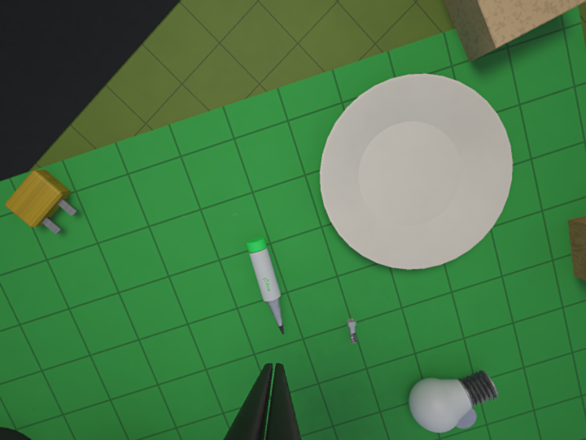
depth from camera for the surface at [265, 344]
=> 35.6 centimeters
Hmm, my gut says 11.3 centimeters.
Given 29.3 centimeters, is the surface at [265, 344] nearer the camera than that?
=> No
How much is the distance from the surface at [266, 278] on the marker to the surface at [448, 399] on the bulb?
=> 19.4 centimeters
